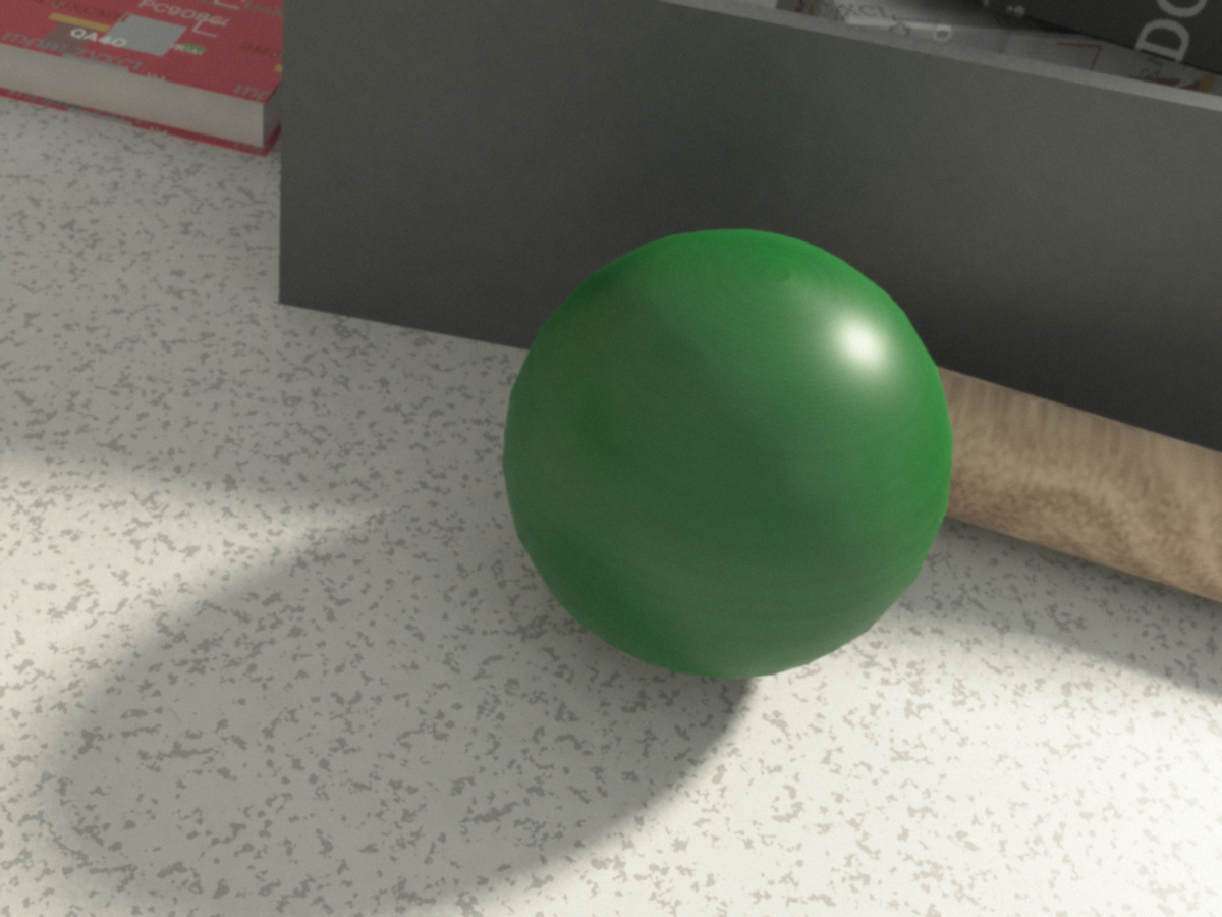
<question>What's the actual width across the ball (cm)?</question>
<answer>6.3 centimeters</answer>
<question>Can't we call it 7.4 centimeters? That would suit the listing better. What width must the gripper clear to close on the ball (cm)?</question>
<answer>6.3 centimeters</answer>
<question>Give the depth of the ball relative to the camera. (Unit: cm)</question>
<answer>18.9 centimeters</answer>
